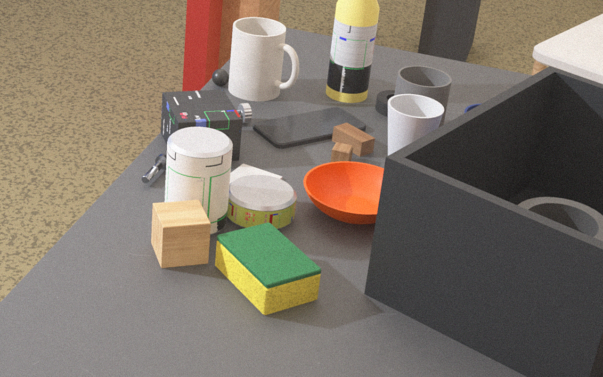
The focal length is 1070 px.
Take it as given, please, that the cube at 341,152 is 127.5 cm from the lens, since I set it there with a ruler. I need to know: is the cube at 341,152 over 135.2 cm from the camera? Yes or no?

no

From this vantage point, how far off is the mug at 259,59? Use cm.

around 139.6 cm

